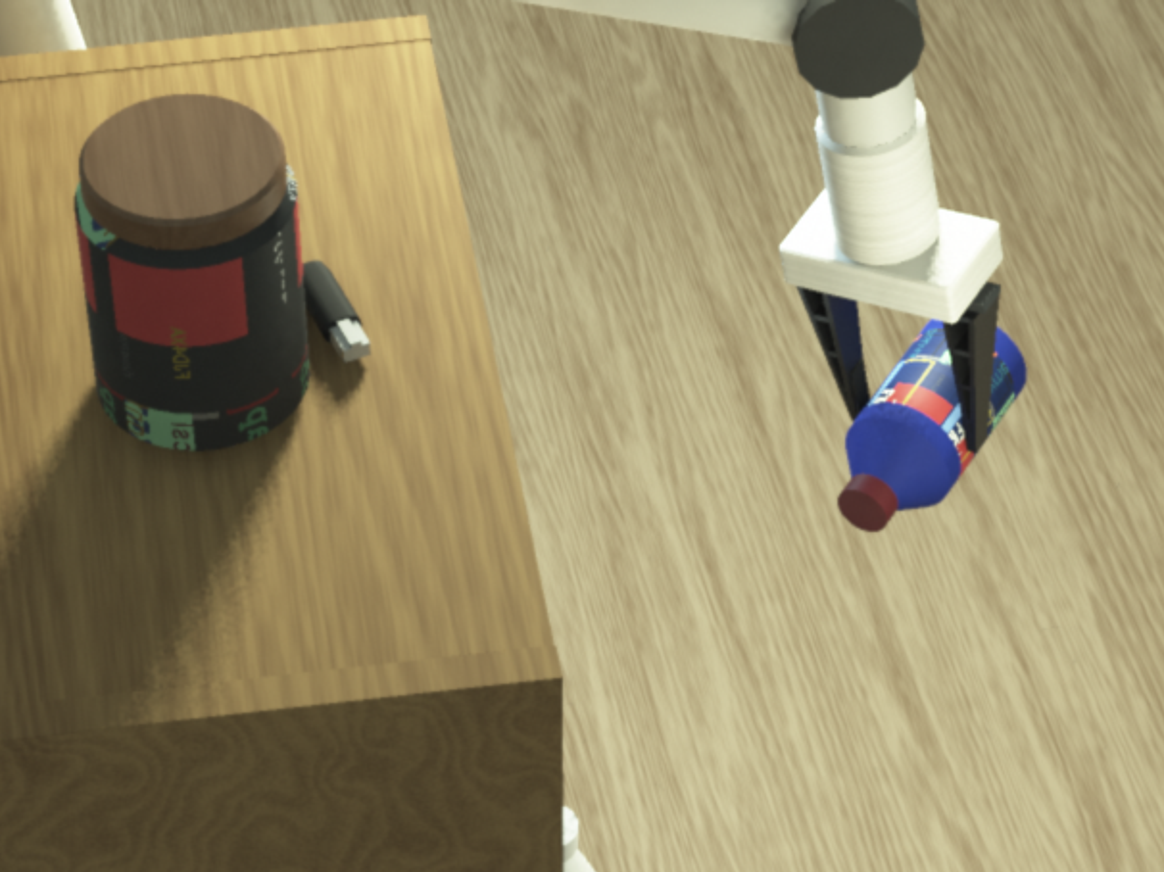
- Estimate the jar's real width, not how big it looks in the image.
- approximately 0.08 metres
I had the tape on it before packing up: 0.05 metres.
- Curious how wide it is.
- 0.05 metres
